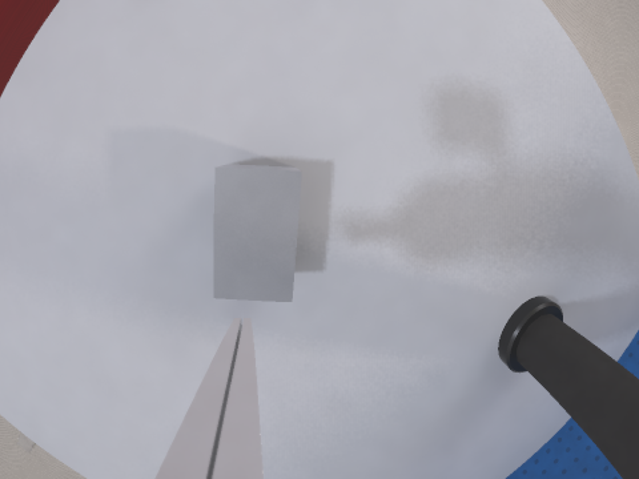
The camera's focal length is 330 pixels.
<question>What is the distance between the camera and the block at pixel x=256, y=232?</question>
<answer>7.7 inches from the camera.</answer>
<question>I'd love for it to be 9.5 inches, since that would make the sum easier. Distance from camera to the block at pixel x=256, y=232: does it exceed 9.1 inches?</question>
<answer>nope</answer>
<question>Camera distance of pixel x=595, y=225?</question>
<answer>12 inches.</answer>
